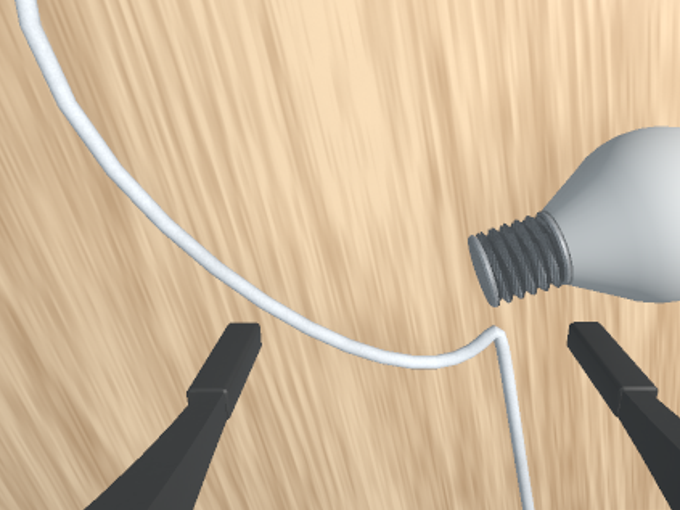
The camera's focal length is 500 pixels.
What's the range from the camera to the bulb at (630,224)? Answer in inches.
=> About 5.2 inches
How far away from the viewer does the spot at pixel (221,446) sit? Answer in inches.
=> About 8.7 inches
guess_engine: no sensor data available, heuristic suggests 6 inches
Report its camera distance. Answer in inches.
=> About 8.7 inches
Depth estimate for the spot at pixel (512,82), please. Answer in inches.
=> About 6.5 inches
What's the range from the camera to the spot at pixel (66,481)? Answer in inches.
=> About 8.9 inches
